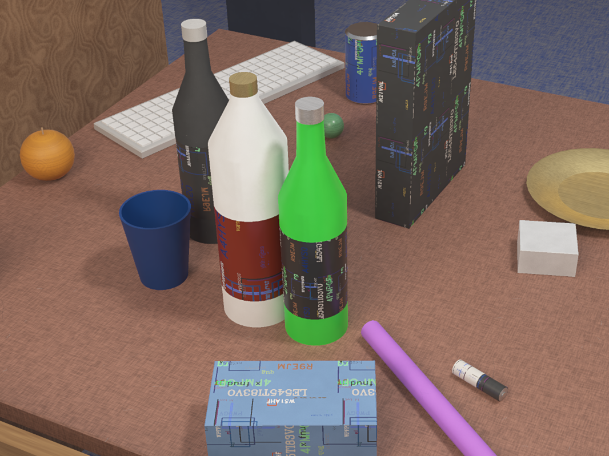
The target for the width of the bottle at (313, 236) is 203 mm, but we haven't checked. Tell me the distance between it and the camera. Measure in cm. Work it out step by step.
Real size ~ 7.4 cm
Edges: (279, 222), (346, 220)
Apparent size = sqrt((346 - 279)**2 + (222 - 220)**2) = 67 px
Focal length ~ 1020 px
Distance = focal length * real size / apparent size = 1020 * 7.4 / 67 = 112.7 cm
